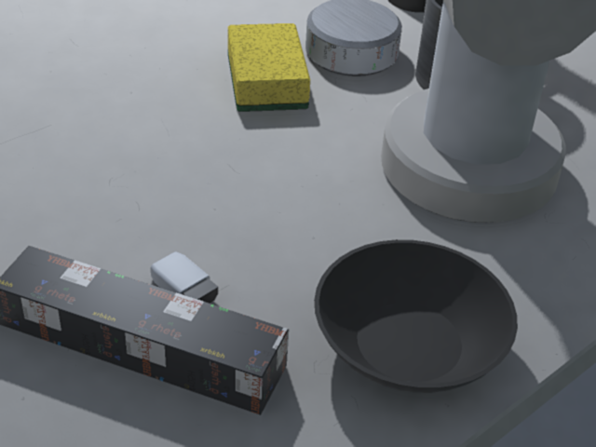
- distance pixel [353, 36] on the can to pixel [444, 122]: 172mm.
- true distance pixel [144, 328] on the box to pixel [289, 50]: 340mm.
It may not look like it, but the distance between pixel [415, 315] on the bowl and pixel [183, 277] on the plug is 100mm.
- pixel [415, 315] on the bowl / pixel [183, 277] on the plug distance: 100mm.
